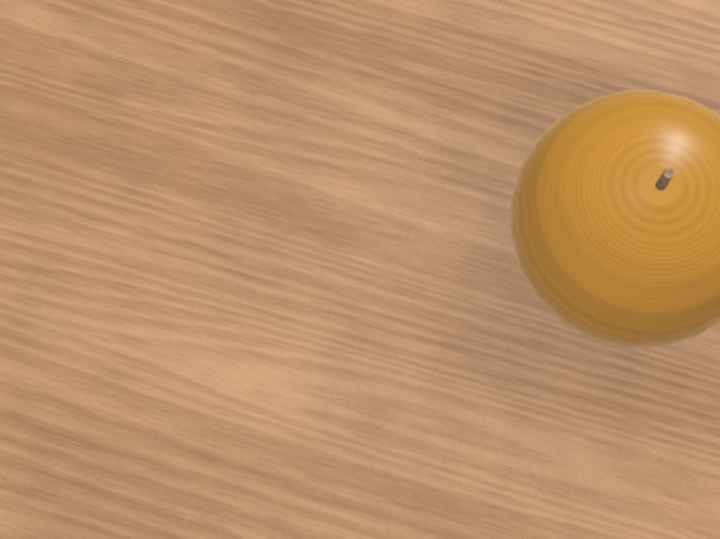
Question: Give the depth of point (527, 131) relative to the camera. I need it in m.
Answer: The camera is separated from point (527, 131) by 0.384 metres.

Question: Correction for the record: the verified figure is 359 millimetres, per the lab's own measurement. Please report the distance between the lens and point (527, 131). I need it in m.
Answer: The z-distance from the camera to point (527, 131) is 0.359 metres.

